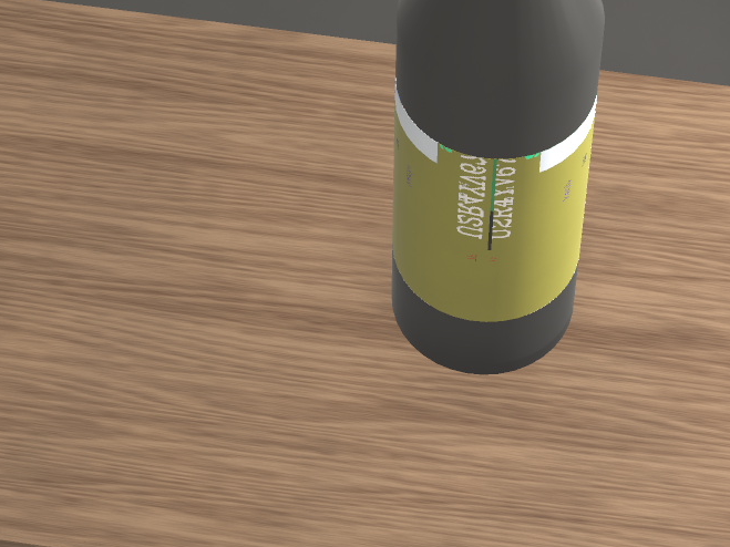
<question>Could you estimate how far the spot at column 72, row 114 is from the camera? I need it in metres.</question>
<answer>1.3 meters</answer>
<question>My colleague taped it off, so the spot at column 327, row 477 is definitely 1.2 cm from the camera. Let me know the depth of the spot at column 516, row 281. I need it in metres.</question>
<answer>1.17 meters</answer>
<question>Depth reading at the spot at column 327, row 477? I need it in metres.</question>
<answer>It looks closer to 1.2 meters, so I'd double-check that 1.2 cm.</answer>
